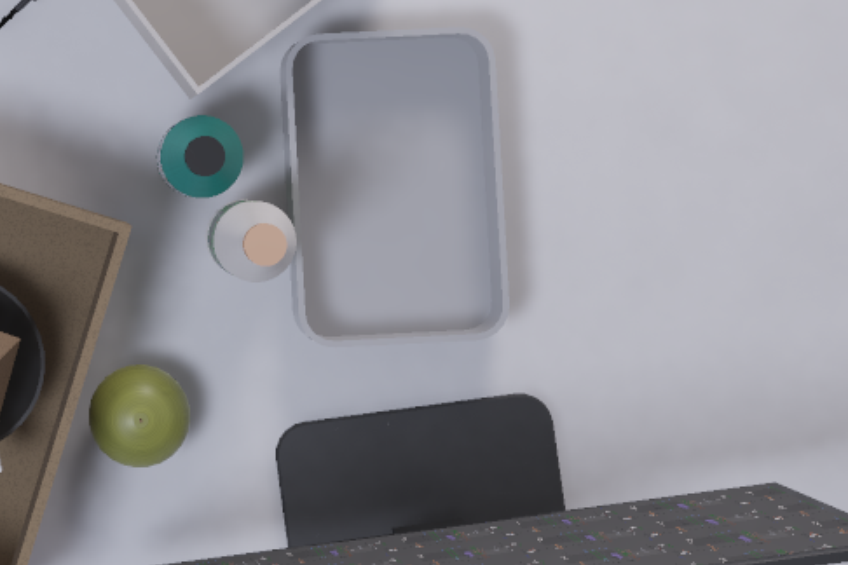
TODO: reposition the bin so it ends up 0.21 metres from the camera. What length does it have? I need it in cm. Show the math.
Distance from the camera ≈ 202.7 cm
Edges: (386, 30), (402, 342)
Size in pixels = √((402 - 386)² + (342 - 30)²) = 312 px
Focal length ≈ 2560 px
Physical size = distance from the camera × size in pixels / focal length = 202.7 × 312 / 2560 = 24.7 cm
